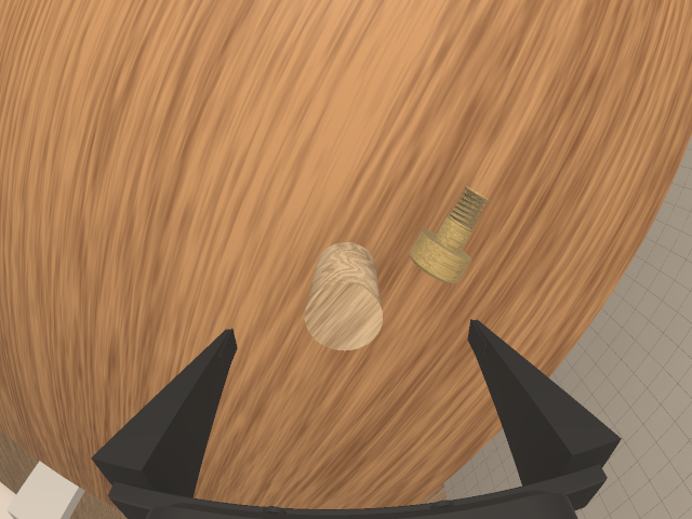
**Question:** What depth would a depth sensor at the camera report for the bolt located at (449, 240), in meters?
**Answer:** 0.171 m.

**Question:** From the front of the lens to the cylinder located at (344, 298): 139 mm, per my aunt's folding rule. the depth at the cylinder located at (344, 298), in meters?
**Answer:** 0.139 m.

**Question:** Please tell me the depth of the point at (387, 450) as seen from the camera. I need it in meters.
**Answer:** 0.244 m.

